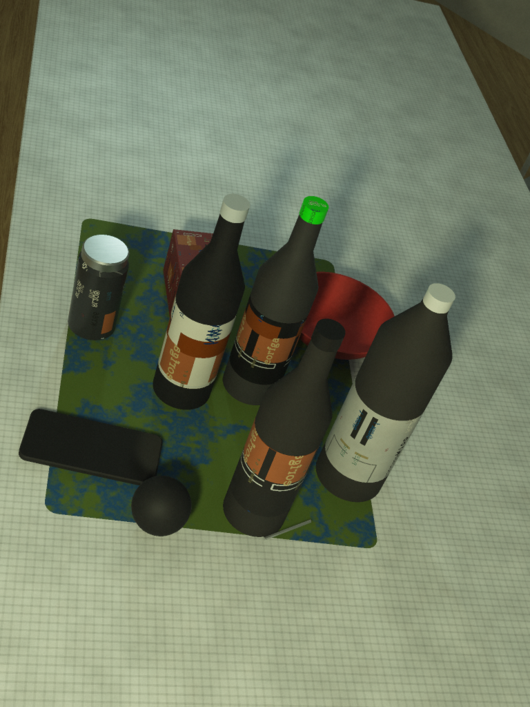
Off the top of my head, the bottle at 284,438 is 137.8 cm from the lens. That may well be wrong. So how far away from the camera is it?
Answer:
101.5 cm
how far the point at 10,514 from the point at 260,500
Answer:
27.4 cm
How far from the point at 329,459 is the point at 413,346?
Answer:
21.5 cm
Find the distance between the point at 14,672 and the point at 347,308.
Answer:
72.7 cm
